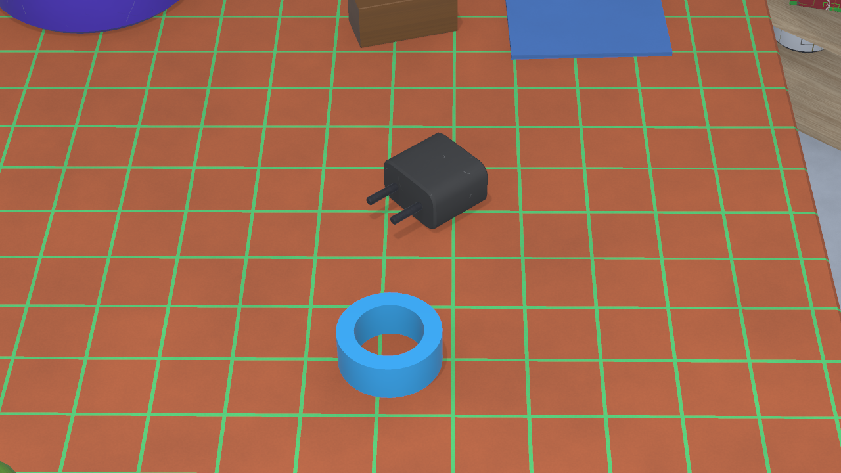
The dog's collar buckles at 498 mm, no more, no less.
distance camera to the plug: 809 mm
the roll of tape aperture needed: 47 mm
